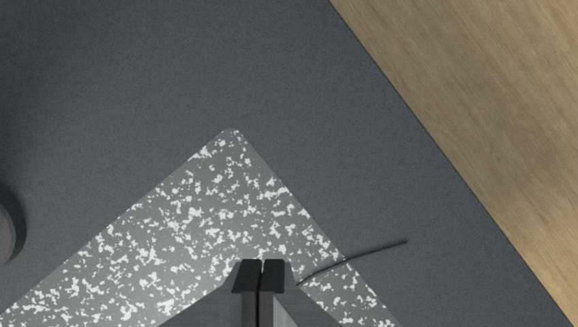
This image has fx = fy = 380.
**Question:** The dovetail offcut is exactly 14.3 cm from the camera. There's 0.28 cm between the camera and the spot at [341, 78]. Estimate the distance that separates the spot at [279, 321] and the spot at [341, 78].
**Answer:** 29.5 cm.

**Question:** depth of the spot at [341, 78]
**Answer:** It looks closer to 38.3 cm, so I'd double-check that 0.28 cm.

